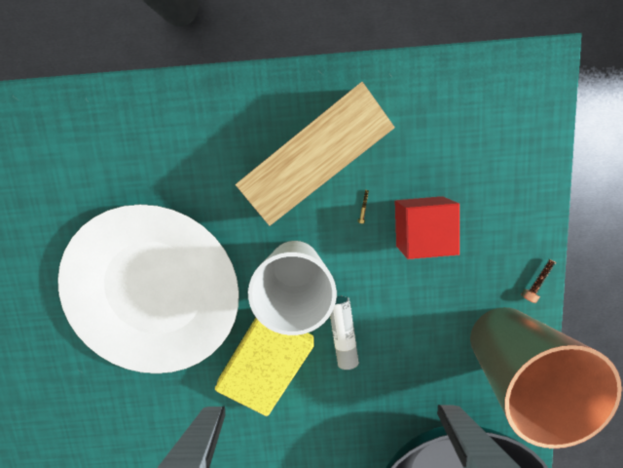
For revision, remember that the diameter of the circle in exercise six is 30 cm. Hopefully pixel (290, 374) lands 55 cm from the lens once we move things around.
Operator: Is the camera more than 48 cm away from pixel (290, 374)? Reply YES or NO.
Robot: NO
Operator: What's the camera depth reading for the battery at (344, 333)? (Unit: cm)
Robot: 39 cm
